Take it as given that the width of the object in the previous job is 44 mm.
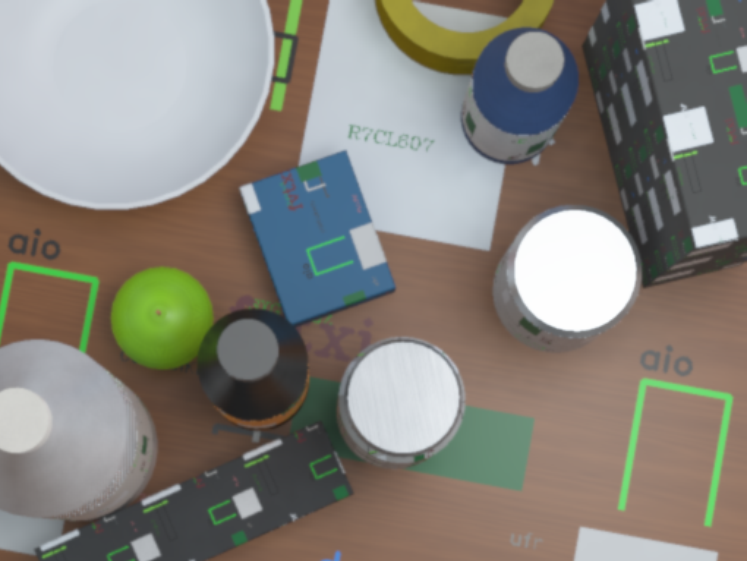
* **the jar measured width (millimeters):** 70
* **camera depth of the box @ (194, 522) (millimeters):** 1324
